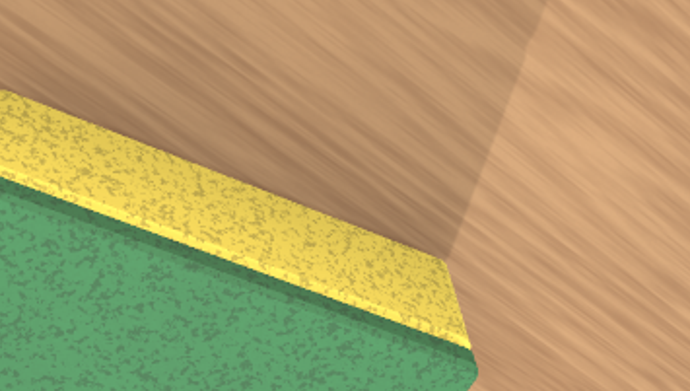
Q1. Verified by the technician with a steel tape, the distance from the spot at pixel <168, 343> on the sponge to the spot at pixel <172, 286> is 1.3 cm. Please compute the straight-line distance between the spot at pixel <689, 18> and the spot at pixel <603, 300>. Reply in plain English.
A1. A straight line from the spot at pixel <689, 18> to the spot at pixel <603, 300> would be 7 cm long.

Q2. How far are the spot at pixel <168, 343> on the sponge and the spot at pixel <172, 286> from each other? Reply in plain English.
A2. Measured point to point, the spot at pixel <168, 343> on the sponge and the spot at pixel <172, 286> are 1.3 cm apart.

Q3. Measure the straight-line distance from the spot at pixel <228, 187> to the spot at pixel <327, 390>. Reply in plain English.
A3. From the spot at pixel <228, 187> to the spot at pixel <327, 390> it is 4.3 cm.

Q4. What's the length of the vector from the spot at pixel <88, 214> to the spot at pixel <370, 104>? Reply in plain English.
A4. Measured in 3D, the distance from the spot at pixel <88, 214> to the spot at pixel <370, 104> is 6.2 cm.

